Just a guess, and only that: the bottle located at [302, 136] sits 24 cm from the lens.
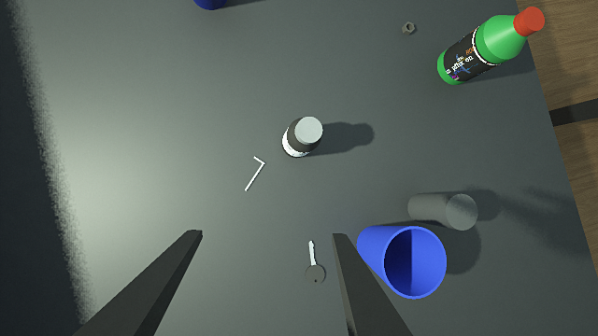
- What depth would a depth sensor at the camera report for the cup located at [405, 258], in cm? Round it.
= 38
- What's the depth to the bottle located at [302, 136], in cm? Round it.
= 31
